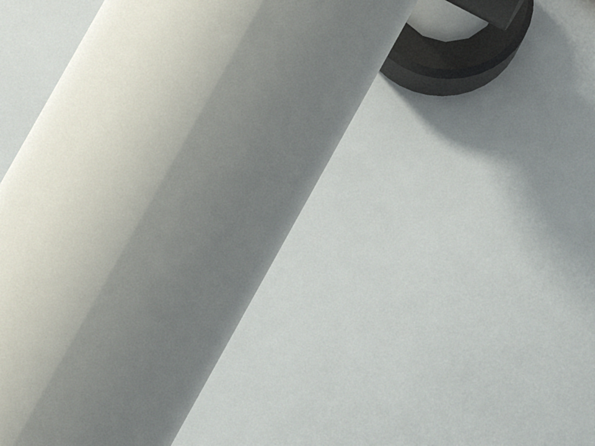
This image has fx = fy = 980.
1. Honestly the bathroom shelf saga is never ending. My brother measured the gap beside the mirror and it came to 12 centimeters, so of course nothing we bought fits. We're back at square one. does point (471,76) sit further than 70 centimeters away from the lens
no
